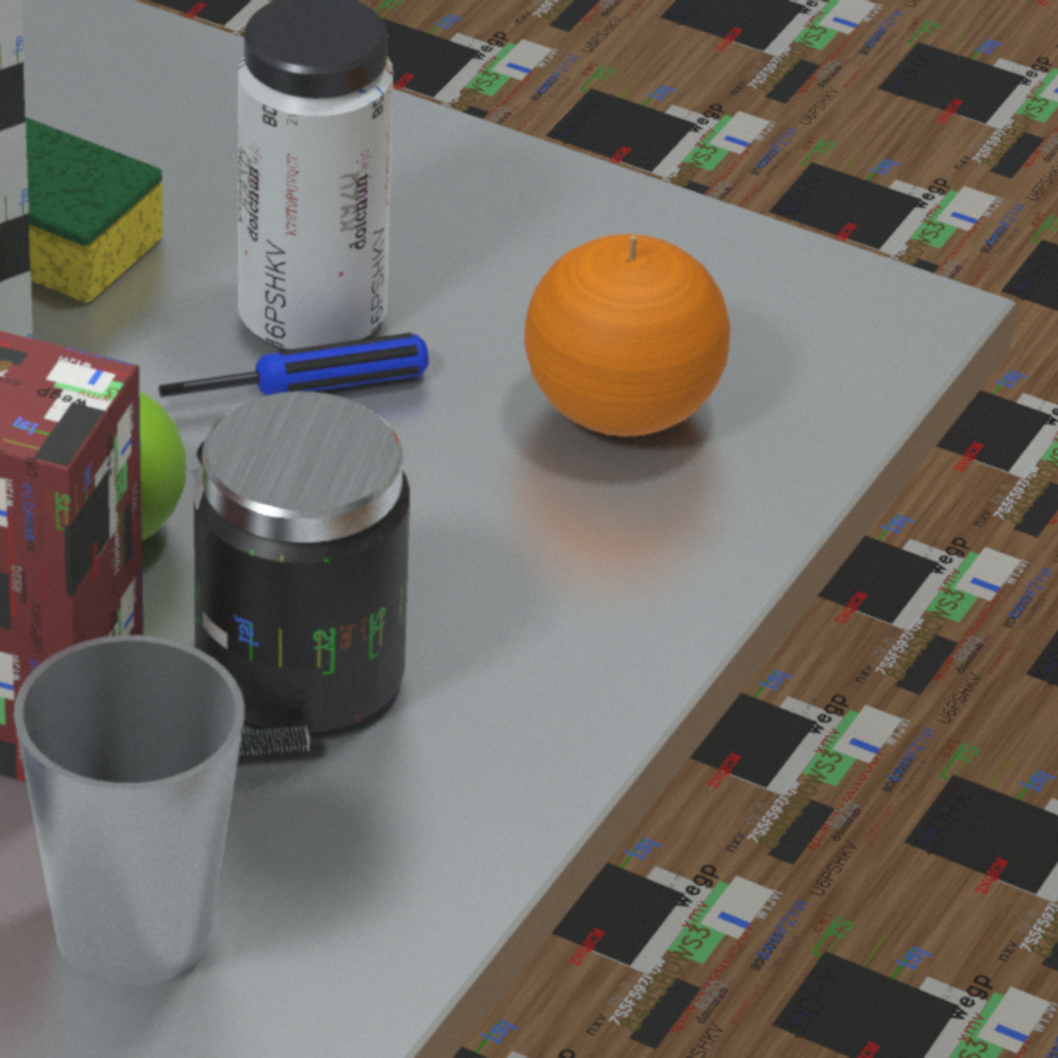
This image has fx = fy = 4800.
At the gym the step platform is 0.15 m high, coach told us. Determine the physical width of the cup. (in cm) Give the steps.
Depth ≈ 164.2 cm
Opposite edges: (36, 828), (231, 791)
Size in the image = sqrt((231 - 36)^2 + (828 - 791)^2) = 198 px
Actual size = depth * size in the image / focal length = 164.2 * 198 / 4800 = 6.8 cm
